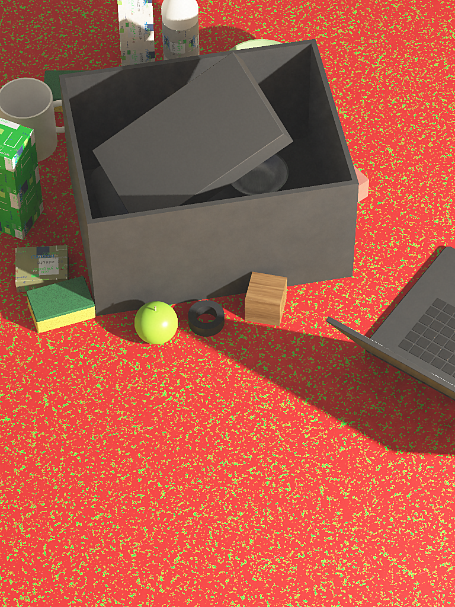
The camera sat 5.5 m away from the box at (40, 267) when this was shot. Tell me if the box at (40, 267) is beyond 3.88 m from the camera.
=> yes
